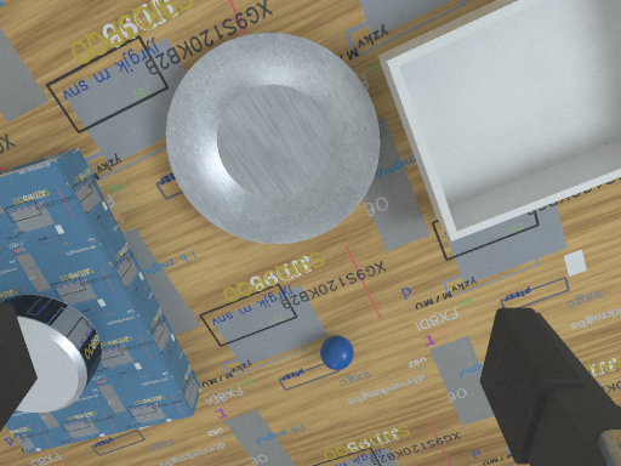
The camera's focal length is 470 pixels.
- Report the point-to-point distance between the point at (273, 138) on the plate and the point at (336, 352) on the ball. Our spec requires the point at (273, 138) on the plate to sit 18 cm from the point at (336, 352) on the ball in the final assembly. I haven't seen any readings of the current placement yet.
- Approximately 17.2 cm.
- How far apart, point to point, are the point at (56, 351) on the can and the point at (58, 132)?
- Approximately 14.8 cm.
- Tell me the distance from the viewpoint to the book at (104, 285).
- Approximately 33.5 cm.
